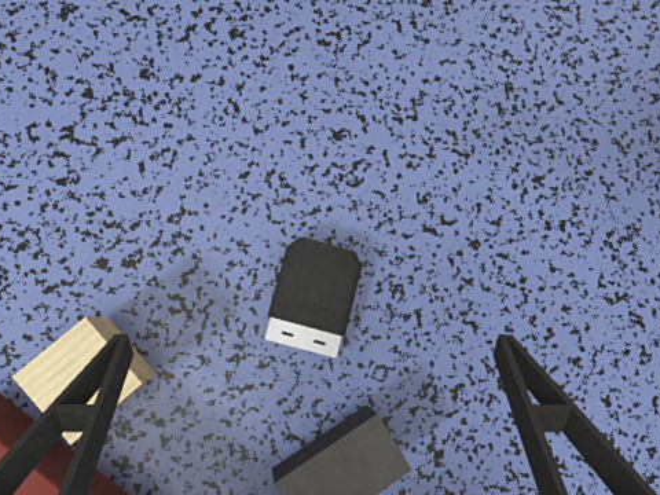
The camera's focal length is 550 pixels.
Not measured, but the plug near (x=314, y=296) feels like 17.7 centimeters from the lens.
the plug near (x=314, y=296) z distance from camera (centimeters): 24.6
